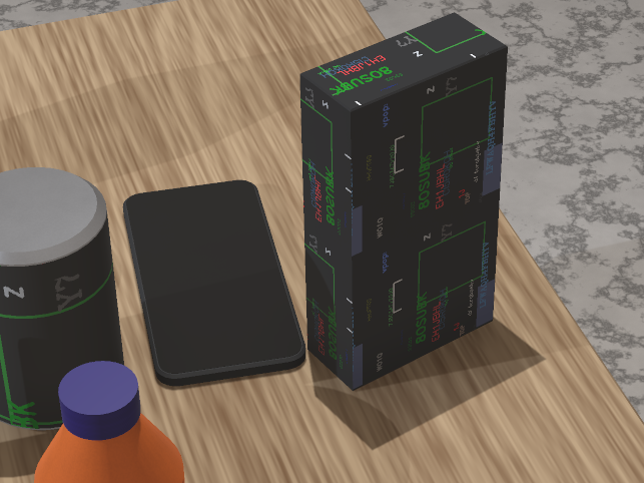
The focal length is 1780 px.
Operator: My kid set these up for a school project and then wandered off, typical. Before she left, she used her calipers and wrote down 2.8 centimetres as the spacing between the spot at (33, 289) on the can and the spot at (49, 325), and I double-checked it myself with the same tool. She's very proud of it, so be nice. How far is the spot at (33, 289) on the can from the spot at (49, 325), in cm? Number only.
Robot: 2.8
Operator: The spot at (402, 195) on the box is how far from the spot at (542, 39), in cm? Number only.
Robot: 205.4
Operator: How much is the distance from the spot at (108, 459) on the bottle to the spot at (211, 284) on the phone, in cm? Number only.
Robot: 33.8
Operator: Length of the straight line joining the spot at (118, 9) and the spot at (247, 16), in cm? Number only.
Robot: 173
